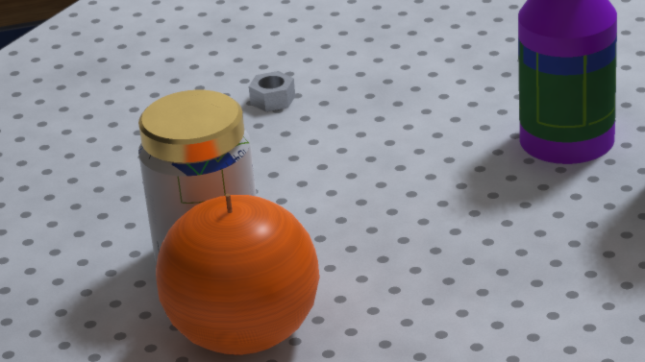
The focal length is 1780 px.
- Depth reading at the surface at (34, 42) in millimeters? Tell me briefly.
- I'd estimate 1233 mm.
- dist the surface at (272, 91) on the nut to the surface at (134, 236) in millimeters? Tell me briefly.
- Estimated: 156 mm.
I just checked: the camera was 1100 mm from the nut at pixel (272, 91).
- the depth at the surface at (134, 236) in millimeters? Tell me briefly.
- 1000 mm from the camera.
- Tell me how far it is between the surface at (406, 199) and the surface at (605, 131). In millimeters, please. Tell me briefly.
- Straight line: 122 mm.
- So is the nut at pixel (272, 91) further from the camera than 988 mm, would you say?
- yes
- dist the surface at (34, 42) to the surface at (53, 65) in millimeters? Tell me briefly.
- It comes to 39 mm.
